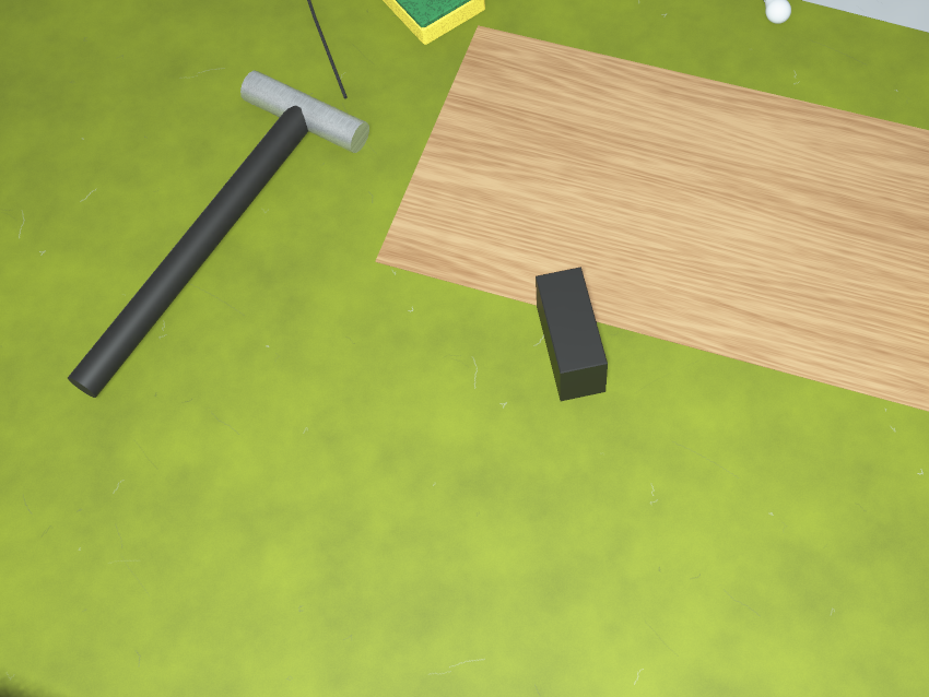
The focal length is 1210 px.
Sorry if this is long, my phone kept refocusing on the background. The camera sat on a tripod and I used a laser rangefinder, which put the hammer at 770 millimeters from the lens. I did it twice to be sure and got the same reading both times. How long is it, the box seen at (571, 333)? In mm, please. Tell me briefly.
It's 75 millimeters long.
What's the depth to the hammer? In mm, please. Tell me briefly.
770 millimeters, going by the figure you gave.
